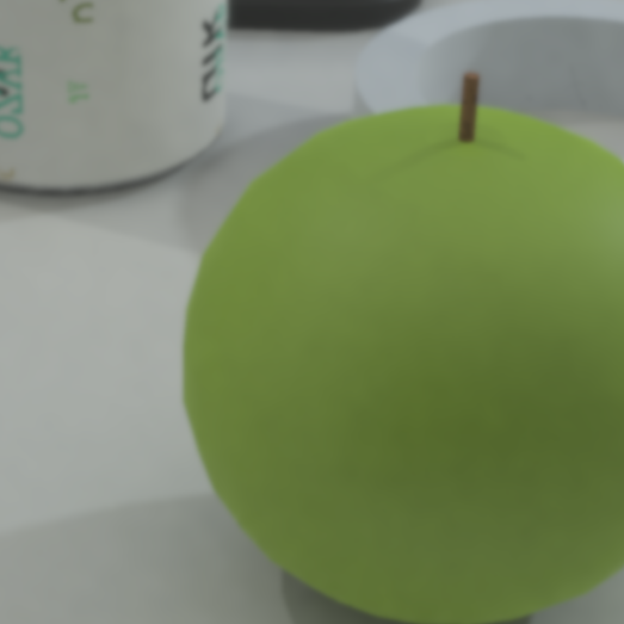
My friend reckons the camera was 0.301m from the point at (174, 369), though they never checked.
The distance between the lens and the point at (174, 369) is 0.391m.
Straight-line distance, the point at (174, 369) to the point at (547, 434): 0.121m.
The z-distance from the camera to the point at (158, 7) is 0.433m.
